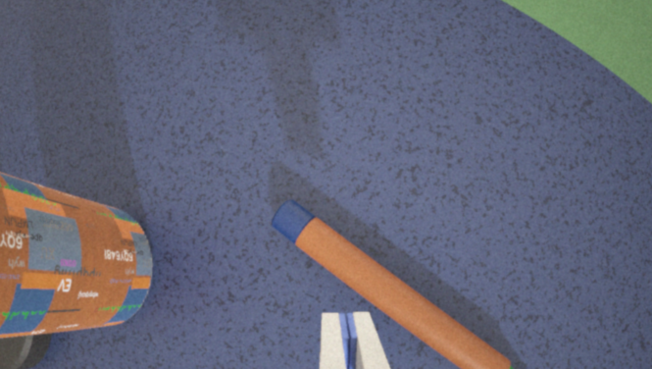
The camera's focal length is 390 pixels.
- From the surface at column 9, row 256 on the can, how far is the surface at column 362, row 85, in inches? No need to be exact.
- Roughly 7 inches
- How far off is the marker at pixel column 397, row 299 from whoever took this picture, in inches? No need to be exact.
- Roughly 6 inches
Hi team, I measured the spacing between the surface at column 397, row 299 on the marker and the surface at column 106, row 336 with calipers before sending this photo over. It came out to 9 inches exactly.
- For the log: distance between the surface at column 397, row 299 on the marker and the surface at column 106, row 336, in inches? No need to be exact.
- 9 inches
